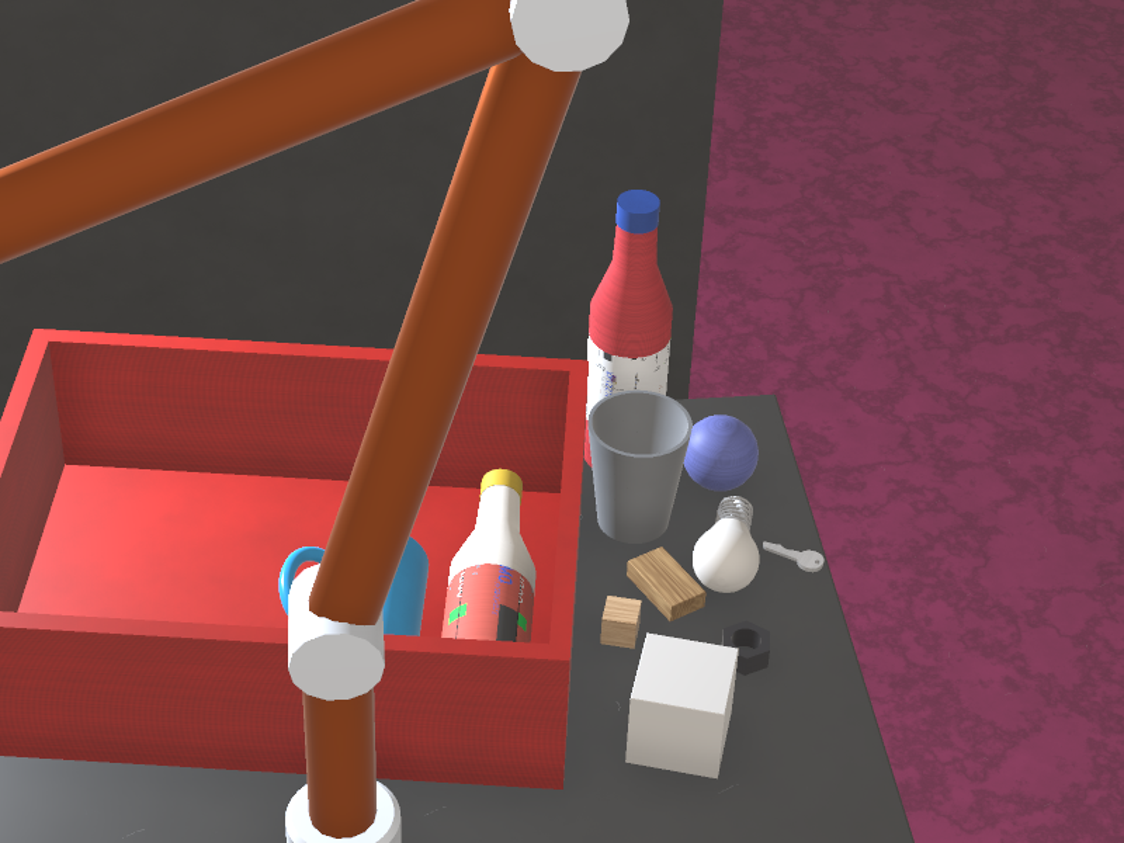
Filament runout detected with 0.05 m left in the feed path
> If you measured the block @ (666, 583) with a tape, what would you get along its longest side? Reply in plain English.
0.06 m or so.
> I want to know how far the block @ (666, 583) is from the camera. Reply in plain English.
1.66 m.
